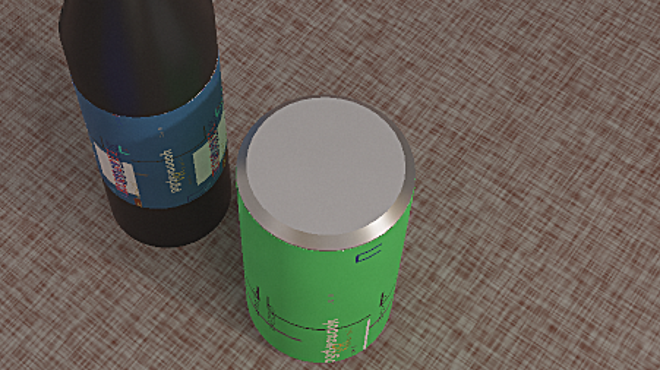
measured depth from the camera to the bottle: 38.6 centimetres
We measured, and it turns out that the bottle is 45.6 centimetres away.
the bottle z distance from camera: 45.6 centimetres
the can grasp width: 7.3 centimetres
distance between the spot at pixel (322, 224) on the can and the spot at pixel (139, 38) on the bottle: 10.9 centimetres
